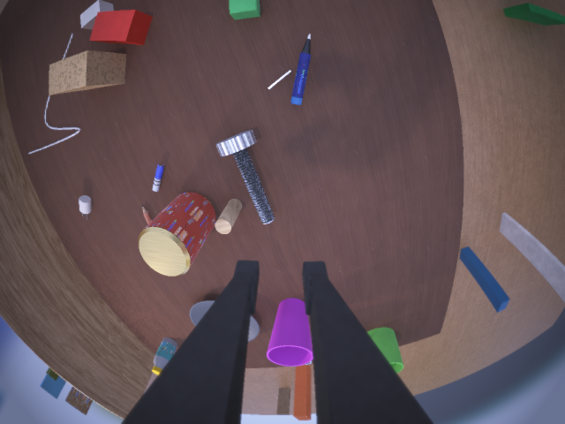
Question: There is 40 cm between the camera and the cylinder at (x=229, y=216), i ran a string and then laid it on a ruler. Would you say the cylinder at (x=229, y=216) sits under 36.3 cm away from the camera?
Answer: nope

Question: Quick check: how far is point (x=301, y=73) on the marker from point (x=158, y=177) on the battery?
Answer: 33.6 cm

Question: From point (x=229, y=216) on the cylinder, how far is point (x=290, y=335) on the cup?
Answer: 28.7 cm

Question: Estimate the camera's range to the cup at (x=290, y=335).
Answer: 46.4 cm

